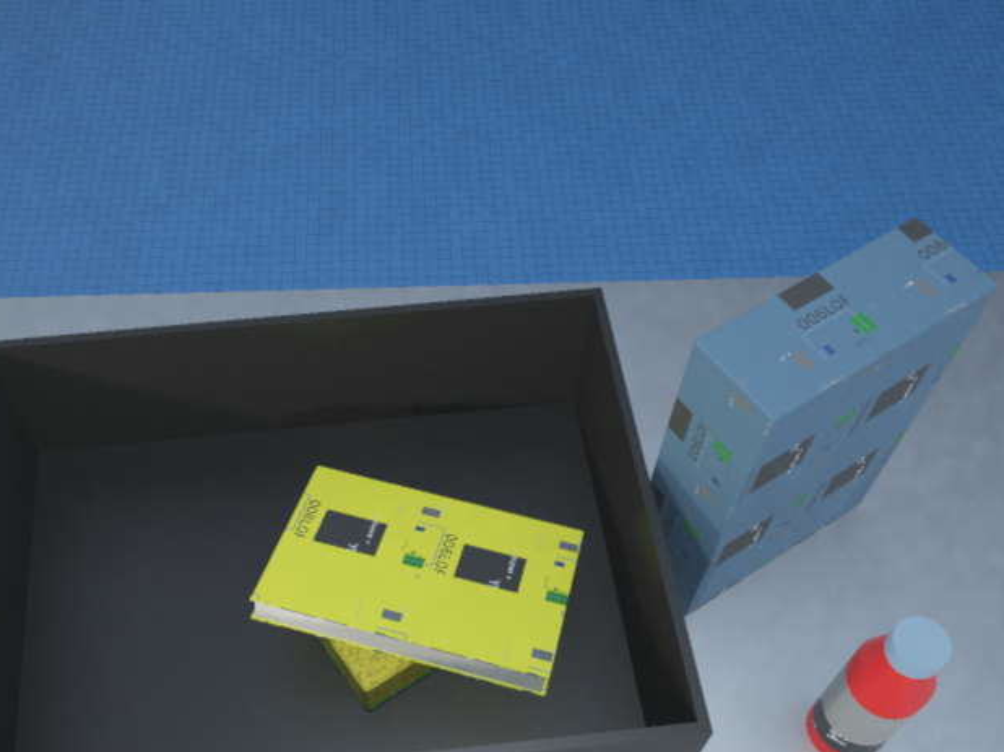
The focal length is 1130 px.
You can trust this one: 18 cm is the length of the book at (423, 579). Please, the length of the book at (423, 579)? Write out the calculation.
Physical span ~ 18.0 cm (your figure)
There's nothing to calculate: the length is 18.0 cm.
